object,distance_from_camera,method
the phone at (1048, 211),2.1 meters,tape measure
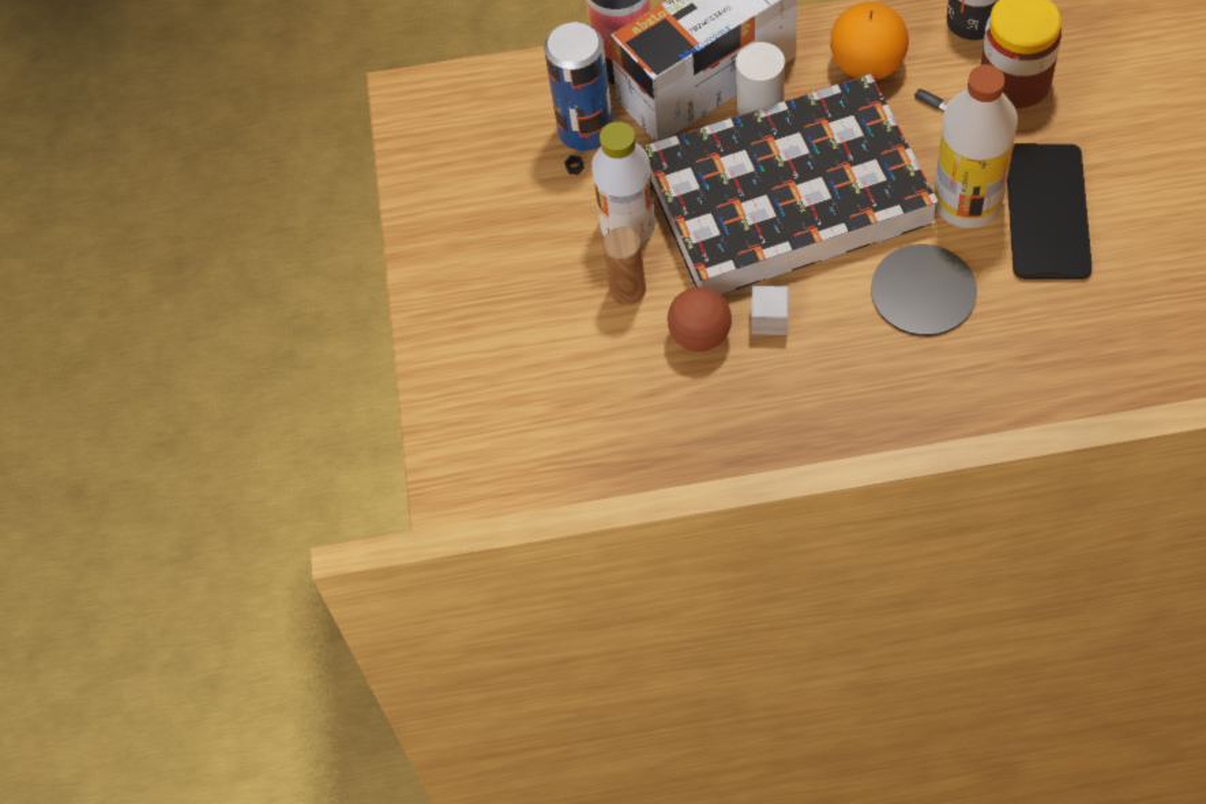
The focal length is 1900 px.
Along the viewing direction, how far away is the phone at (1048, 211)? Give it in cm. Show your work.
Distance from the camera ≈ 210.0 cm (from the question)
There's nothing to calculate: the depth is 210.0 cm.
